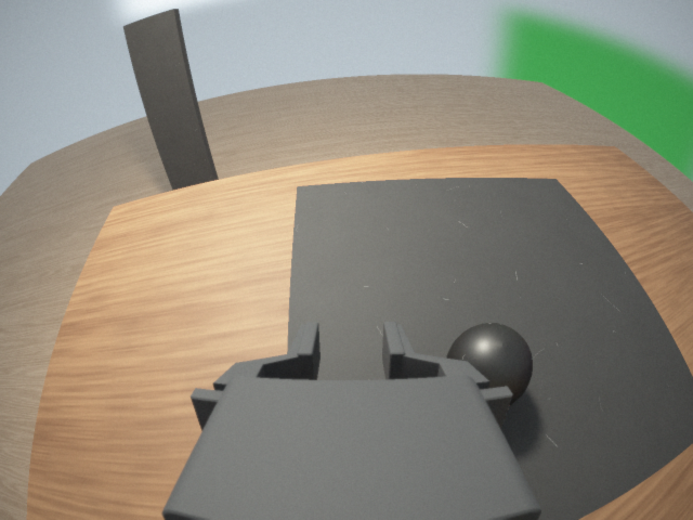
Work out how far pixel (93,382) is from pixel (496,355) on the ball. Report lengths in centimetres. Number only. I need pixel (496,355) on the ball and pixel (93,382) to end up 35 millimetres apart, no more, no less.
30.3
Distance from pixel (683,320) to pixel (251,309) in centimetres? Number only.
44.8
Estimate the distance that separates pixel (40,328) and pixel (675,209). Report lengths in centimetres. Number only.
249
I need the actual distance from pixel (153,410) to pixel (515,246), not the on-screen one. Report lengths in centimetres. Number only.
35.4
